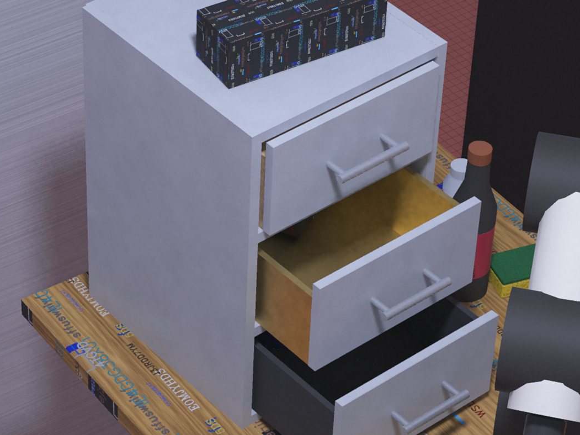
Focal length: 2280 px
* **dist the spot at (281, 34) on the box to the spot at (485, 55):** 5.6 feet
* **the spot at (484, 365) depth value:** 9.1 feet
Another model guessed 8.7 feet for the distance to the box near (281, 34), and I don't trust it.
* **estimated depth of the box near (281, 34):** 8.3 feet
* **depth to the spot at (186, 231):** 8.8 feet
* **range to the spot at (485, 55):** 13.8 feet
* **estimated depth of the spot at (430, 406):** 9 feet
